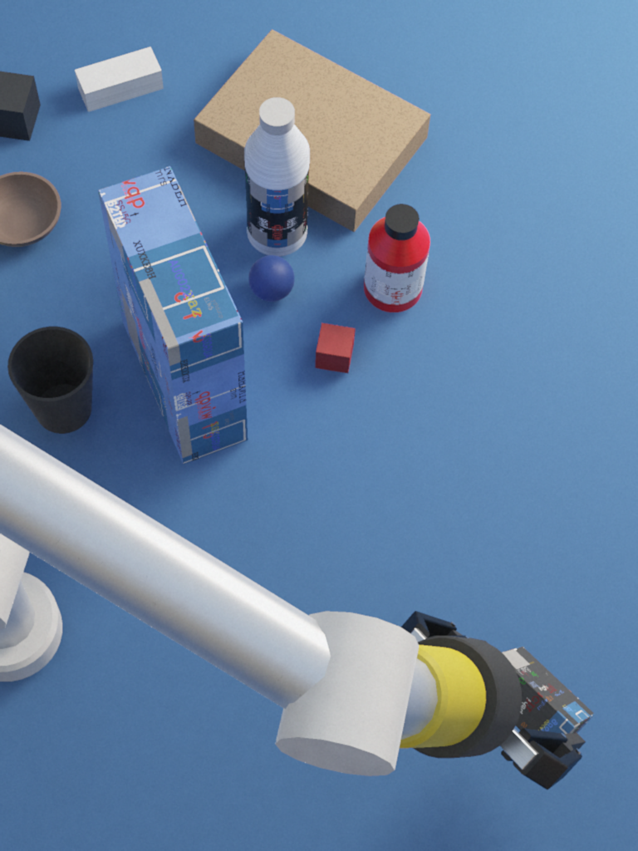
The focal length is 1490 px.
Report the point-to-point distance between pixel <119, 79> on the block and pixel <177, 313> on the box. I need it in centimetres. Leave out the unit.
42.4
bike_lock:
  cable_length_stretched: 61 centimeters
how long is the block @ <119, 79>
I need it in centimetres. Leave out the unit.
8.1
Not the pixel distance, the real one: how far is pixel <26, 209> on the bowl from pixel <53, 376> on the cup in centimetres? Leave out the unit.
19.3
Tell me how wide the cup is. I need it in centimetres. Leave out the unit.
6.9
